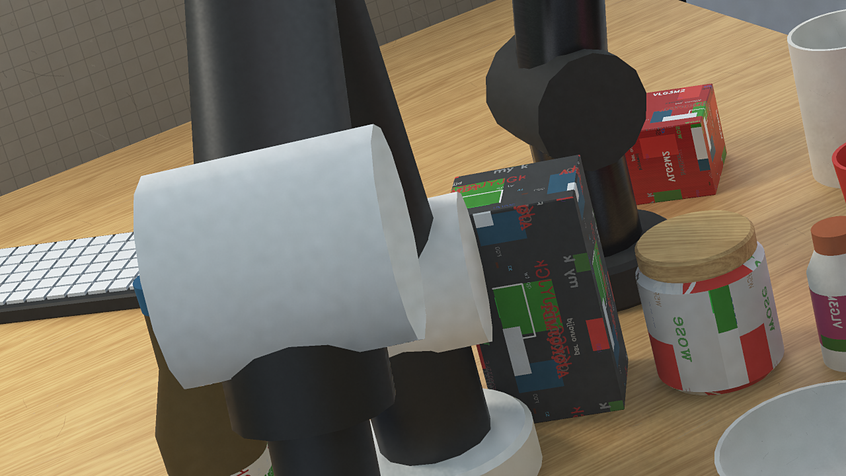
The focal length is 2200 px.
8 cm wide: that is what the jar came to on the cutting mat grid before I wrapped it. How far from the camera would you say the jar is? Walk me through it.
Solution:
Actual size ≈ 8.0 cm, as given
Edges: (644, 317), (771, 288)
Size in the image = √((771 - 644)² + (317 - 288)²) = 130 px
Distance from the camera = focal length · actual size / size in the image = 2200 · 8.0 / 130 = 135.4 cm
